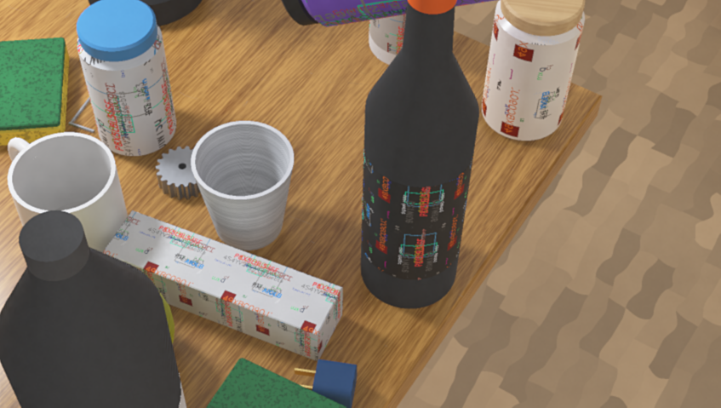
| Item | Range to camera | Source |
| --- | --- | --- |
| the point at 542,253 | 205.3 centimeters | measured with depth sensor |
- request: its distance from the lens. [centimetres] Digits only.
205.3
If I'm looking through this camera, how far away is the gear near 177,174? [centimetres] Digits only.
93.7
